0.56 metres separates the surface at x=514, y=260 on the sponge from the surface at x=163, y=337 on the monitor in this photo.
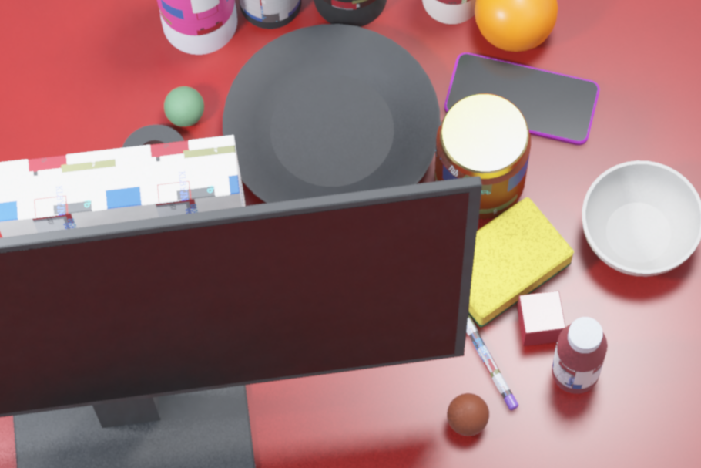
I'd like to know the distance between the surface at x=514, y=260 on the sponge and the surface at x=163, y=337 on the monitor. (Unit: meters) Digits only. 0.56
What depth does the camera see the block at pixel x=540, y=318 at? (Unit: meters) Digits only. 2.61
